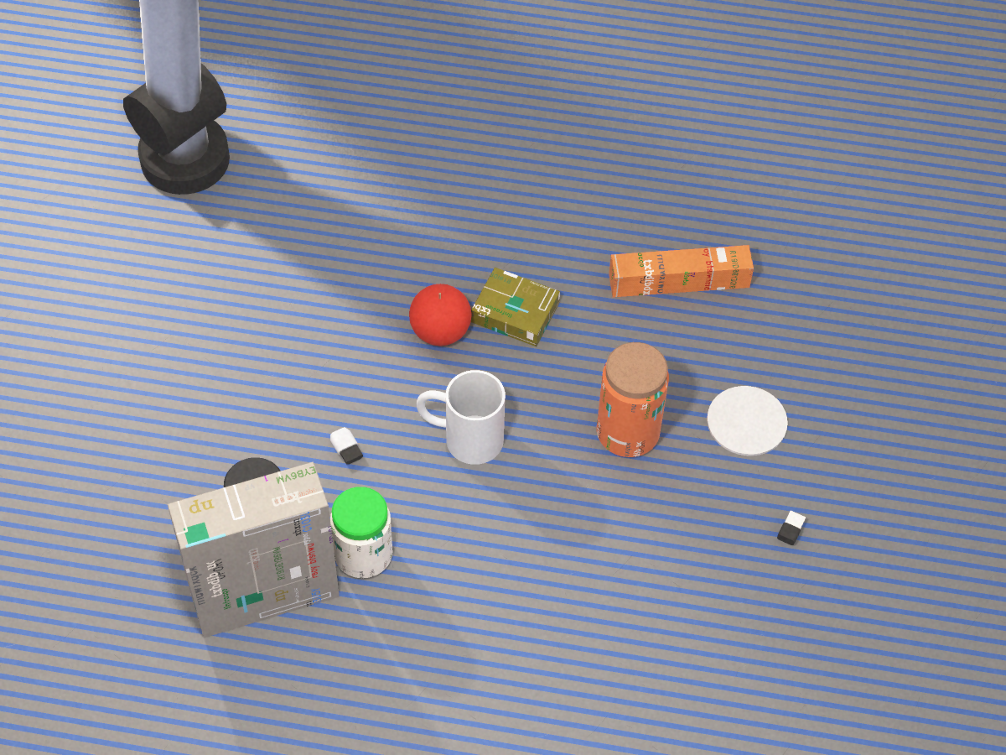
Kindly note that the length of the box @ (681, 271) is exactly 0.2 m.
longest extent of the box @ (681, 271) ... 0.2 m.
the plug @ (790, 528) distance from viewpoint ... 2.5 m.
